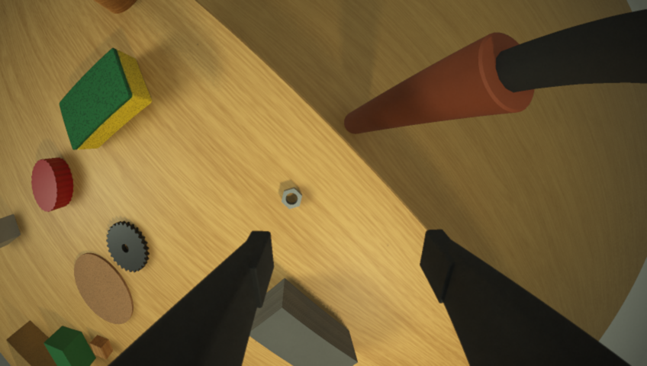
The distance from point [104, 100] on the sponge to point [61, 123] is 12 cm.
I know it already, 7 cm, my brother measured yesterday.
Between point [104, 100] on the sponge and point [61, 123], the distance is 7 cm.
